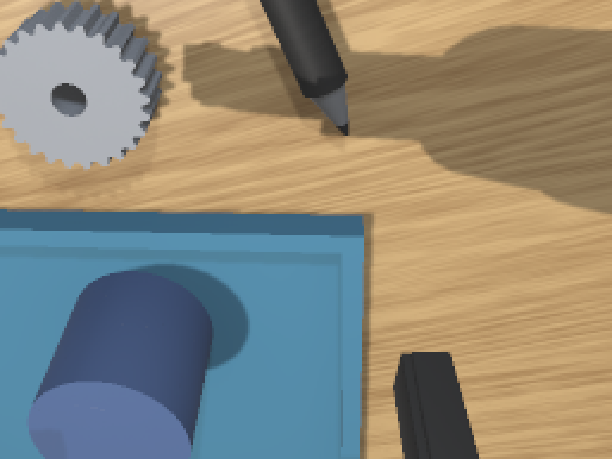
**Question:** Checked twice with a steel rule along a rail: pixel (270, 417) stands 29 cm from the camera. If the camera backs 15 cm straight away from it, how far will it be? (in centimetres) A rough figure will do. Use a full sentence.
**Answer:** Going by the figure you gave, it's 44 cm.

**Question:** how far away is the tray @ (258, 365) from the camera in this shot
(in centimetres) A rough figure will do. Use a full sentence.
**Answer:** The range from the camera to the tray @ (258, 365) is 27 cm.

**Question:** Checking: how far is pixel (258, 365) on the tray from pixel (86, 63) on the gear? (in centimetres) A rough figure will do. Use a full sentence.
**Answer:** A straight line from pixel (258, 365) on the tray to pixel (86, 63) on the gear would be 13 cm long.

